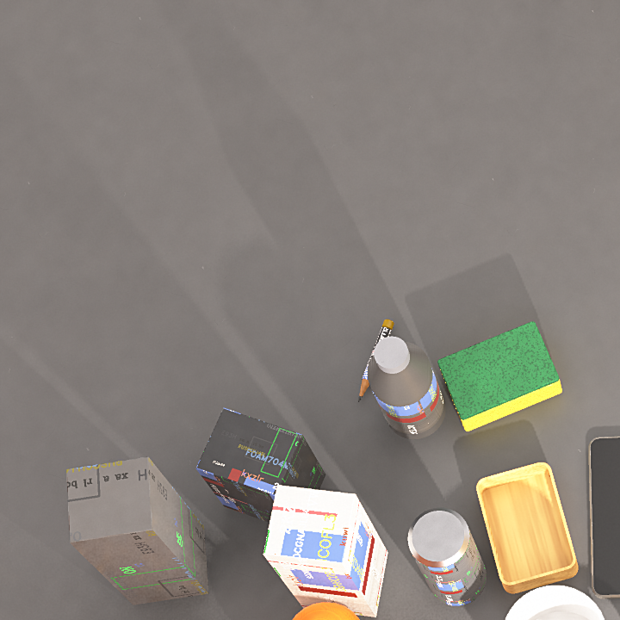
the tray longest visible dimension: 11 centimeters.
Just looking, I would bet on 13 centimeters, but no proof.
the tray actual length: 11 centimeters.
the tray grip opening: 7 centimeters.
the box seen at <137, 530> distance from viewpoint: 181 centimeters.
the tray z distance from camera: 199 centimeters.
